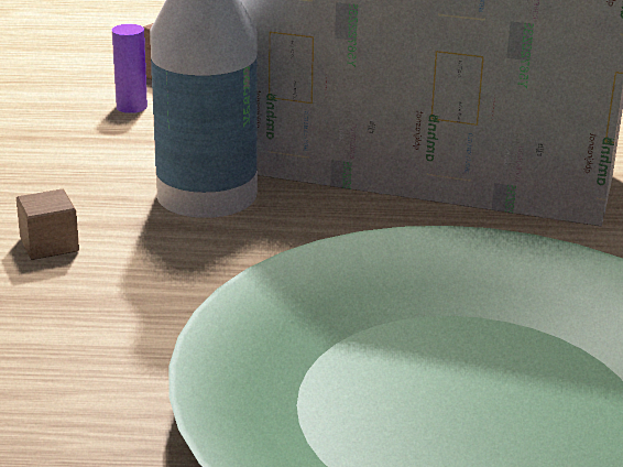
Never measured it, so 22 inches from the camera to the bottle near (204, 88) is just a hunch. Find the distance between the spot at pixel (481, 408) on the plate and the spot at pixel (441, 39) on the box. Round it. Roughly 8 inches
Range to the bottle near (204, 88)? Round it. Roughly 26 inches
